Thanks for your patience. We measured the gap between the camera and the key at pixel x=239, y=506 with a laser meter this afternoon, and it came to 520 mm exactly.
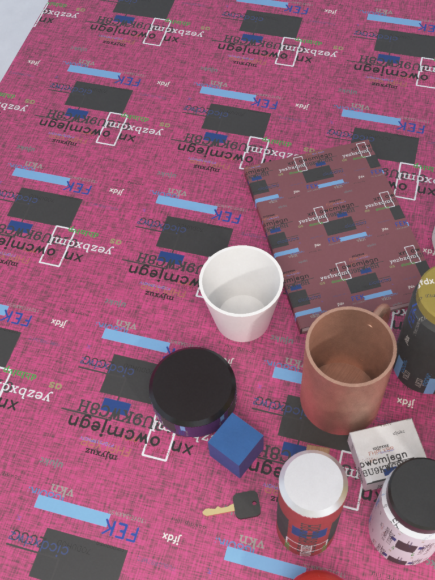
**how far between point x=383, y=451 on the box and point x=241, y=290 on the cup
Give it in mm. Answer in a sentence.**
As the crow flies, point x=383, y=451 on the box to point x=241, y=290 on the cup is 165 mm.

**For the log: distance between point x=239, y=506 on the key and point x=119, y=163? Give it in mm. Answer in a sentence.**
The 3D distance between point x=239, y=506 on the key and point x=119, y=163 comes to 325 mm.

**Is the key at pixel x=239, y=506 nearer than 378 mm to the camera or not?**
nope

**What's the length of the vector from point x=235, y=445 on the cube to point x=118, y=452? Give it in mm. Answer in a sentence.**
The direct distance between point x=235, y=445 on the cube and point x=118, y=452 works out to 89 mm.

